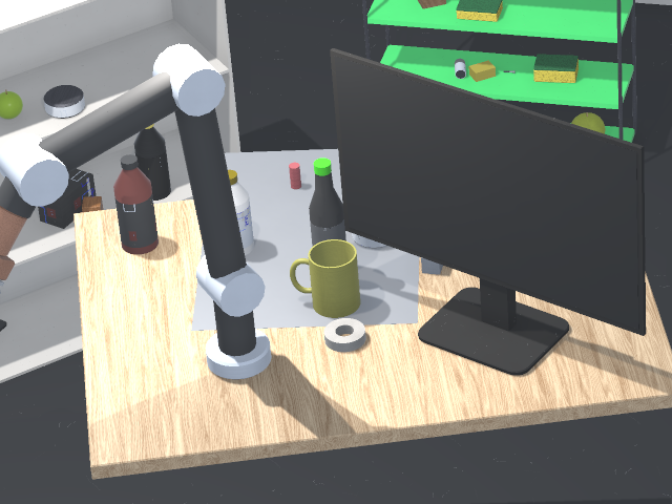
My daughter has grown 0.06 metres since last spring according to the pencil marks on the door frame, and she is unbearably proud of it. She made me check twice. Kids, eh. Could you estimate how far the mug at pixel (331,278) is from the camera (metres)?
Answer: 5.1 metres
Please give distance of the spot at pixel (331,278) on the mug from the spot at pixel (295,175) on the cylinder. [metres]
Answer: 0.41 metres
